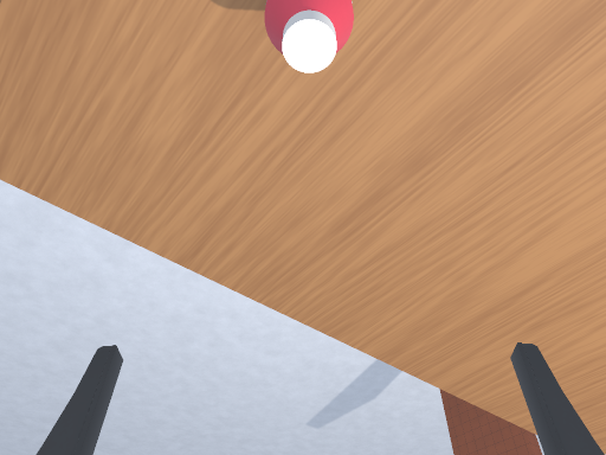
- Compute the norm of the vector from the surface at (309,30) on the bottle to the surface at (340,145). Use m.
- 0.205 m
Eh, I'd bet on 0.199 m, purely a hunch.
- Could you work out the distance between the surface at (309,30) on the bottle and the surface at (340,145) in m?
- 0.205 m
